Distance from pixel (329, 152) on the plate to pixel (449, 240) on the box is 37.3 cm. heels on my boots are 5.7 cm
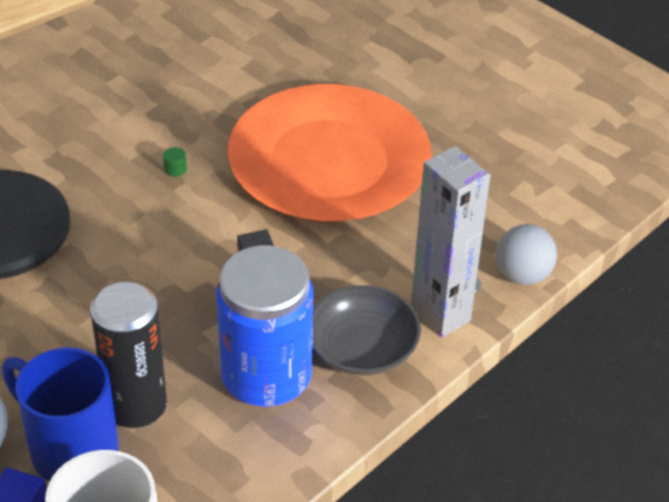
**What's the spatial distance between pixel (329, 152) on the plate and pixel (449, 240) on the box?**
37.3 cm

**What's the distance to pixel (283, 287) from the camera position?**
about 155 cm

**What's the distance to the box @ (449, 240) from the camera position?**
about 161 cm

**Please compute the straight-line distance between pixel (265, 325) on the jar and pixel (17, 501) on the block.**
about 31 cm

